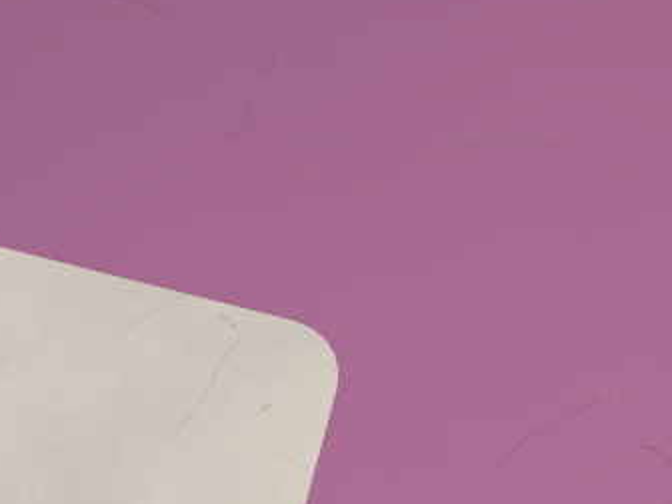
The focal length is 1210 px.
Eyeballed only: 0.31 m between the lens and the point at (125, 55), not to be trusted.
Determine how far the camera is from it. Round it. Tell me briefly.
Somewhere near 0.35 m.
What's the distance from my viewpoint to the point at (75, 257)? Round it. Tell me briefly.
Depth: 0.32 m.
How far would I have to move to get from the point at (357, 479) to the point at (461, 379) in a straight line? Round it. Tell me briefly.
About 0.04 m.
